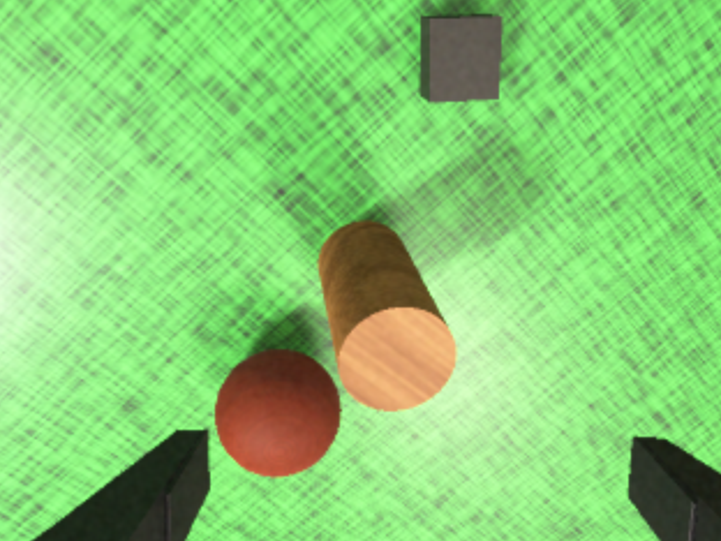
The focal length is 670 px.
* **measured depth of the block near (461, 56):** 0.261 meters.
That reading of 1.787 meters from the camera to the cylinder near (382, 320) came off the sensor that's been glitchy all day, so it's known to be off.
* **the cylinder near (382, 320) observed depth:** 0.225 meters.
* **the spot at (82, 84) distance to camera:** 0.264 meters.
